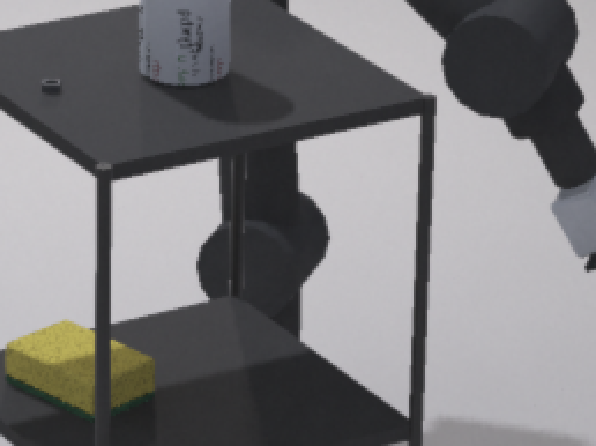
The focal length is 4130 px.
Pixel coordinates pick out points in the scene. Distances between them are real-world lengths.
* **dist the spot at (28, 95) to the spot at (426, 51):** 1.63 metres
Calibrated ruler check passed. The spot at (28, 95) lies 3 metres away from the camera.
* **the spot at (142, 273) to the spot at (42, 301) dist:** 0.12 metres
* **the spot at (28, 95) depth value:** 3 metres
